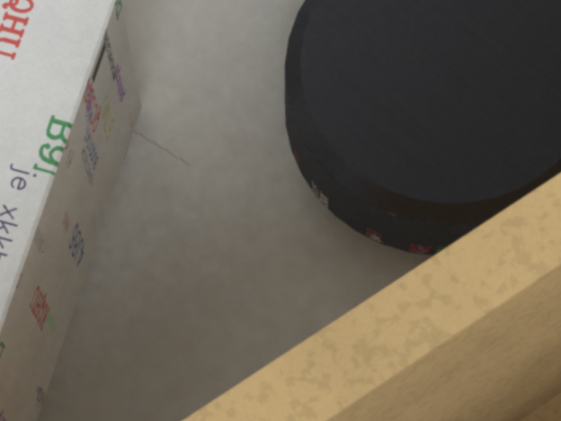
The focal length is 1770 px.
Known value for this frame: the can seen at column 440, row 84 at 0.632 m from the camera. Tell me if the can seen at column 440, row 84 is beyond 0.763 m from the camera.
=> no
